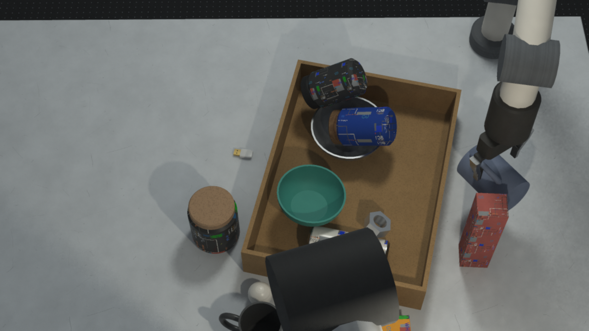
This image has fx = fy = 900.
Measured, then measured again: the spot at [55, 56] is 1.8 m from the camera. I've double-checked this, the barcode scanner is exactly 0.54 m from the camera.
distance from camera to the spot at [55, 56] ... 1.8 m.
